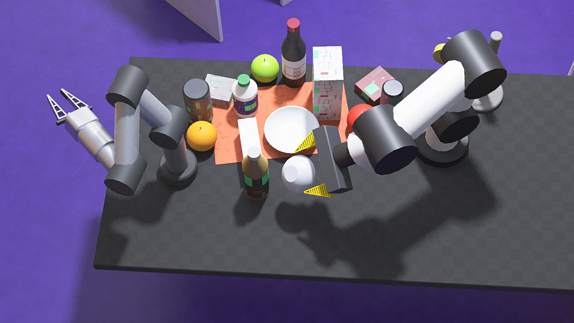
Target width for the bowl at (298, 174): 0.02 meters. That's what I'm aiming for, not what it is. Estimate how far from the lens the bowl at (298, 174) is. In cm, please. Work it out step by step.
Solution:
Actual span ≈ 7.9 cm
Edges: (284, 183), (313, 164)
Span in pixels = √((313 - 284)² + (183 - 164)²) = 35 px
Focal length ≈ 940 px
Distance from the camera = focal length · actual span / span in pixels = 940 · 7.9 / 35 = 212.2 cm
